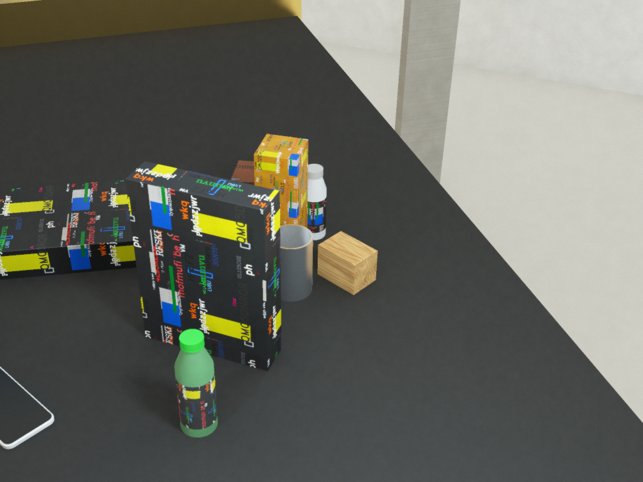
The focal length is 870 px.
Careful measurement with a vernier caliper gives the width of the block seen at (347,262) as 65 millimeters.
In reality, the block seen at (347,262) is 65 millimeters wide.
